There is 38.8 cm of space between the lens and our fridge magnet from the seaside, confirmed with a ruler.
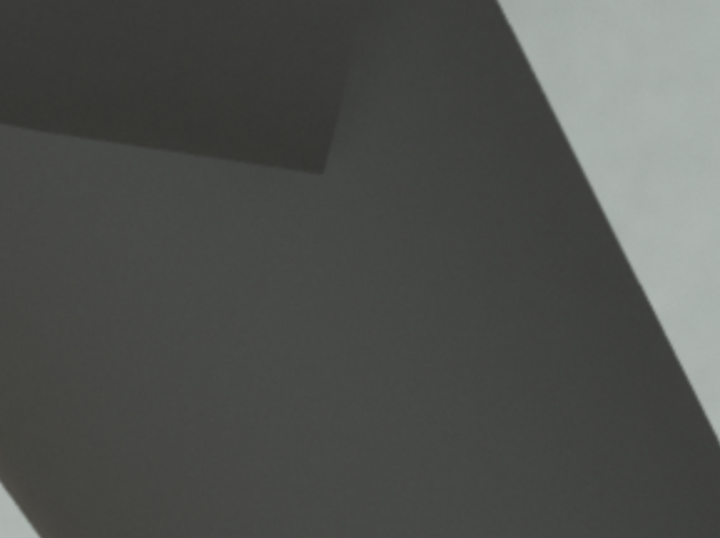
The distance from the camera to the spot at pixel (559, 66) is 165.8 cm.
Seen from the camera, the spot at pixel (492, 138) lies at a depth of 36.1 cm.
